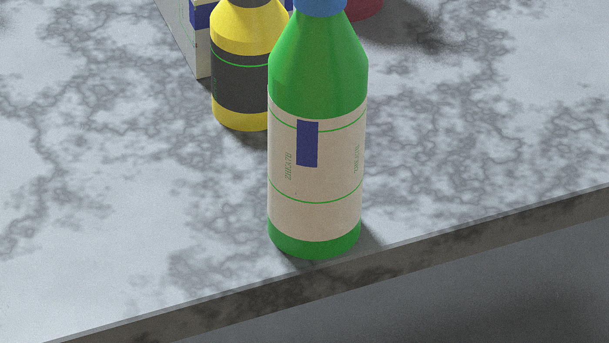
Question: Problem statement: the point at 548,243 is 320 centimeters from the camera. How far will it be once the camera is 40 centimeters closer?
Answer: It works out to 280 centimeters.

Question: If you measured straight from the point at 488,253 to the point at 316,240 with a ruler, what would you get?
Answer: 178 centimeters

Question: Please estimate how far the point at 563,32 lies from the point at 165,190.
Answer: 44.7 centimeters

